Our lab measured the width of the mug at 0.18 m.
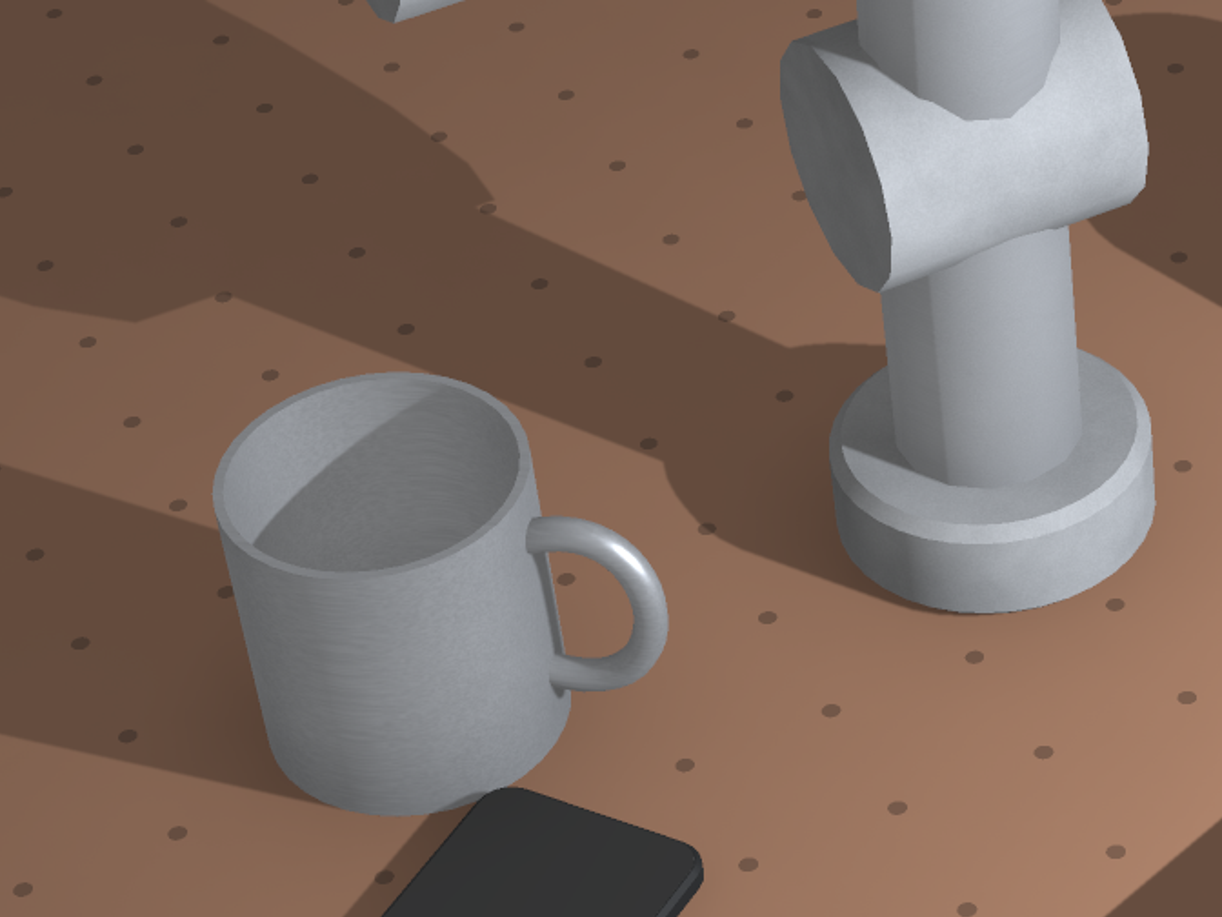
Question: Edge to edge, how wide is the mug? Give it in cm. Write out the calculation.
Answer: Actual size ≈ 18.0 cm, as given
So the width is 18.0 cm.
